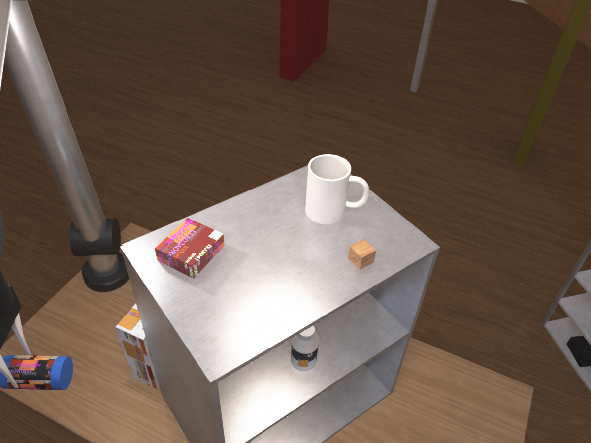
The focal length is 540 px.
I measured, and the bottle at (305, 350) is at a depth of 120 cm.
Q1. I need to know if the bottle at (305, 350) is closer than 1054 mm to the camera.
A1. no

